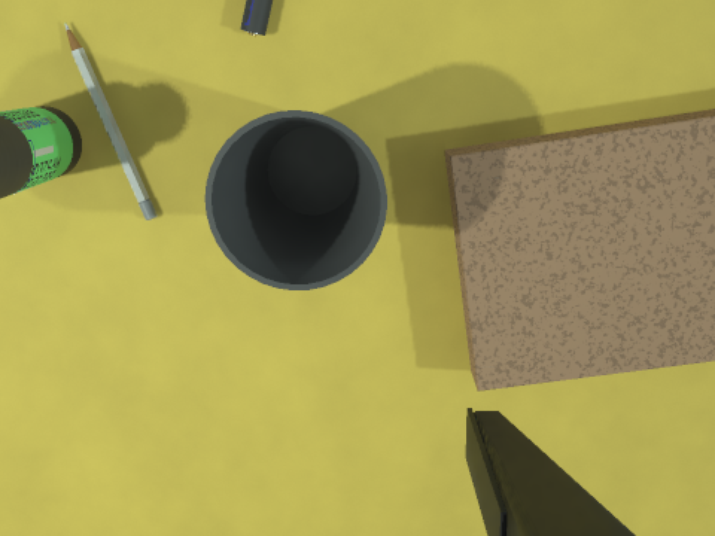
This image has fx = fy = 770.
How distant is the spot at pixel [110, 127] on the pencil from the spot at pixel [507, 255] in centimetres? Around 24 centimeters
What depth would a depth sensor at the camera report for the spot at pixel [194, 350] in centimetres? Around 48.6 centimeters
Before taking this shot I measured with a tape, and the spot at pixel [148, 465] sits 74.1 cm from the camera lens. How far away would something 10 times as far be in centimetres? 741 centimeters
